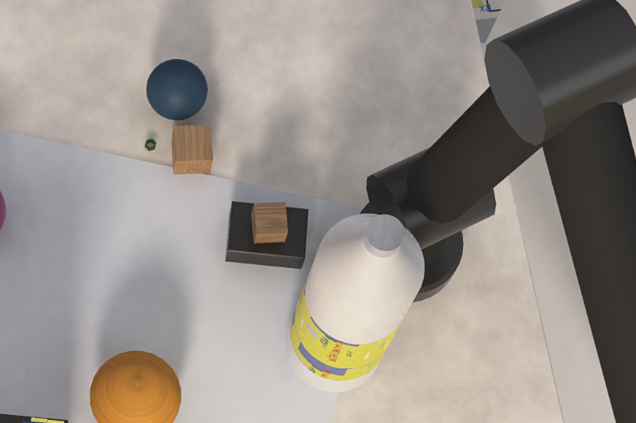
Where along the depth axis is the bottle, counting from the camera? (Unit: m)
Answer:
The camera is 1.64m from the bottle.
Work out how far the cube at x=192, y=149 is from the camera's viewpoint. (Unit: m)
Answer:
1.89m.
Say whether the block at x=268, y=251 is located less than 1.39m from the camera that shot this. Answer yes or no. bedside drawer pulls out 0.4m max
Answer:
No
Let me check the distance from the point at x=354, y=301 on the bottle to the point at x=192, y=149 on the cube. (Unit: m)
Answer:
About 0.32m, straight-line.
